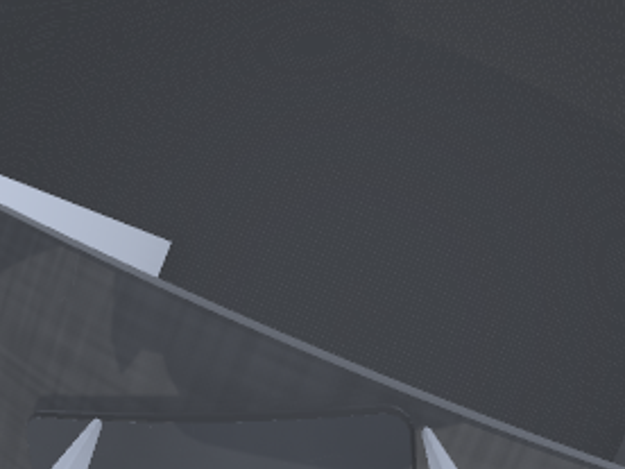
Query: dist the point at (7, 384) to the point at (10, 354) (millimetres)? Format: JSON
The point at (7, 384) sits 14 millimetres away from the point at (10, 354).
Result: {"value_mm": 14}
